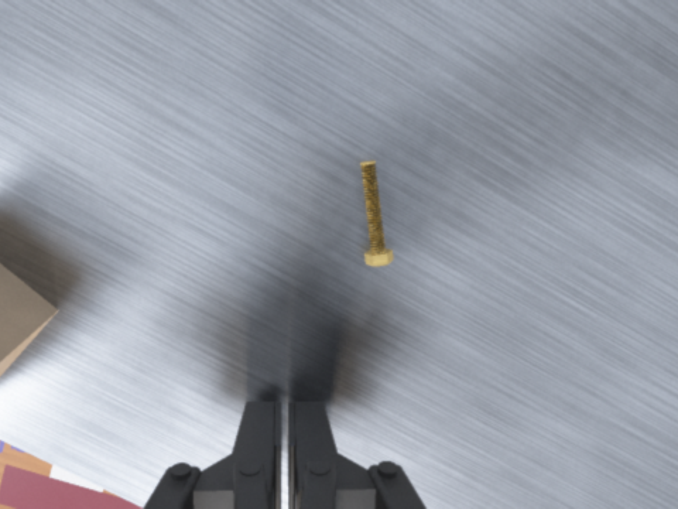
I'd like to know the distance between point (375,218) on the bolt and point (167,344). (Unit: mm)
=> approx. 66 mm
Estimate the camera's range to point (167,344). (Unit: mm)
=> approx. 165 mm
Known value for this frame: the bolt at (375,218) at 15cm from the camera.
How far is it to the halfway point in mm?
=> 75 mm
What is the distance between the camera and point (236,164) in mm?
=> approx. 149 mm
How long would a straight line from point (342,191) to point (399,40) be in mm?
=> approx. 38 mm
